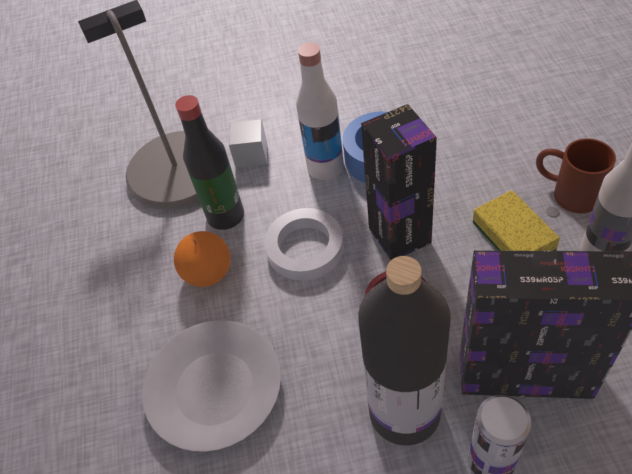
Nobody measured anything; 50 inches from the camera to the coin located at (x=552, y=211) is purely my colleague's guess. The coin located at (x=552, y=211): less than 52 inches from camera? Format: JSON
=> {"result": true}
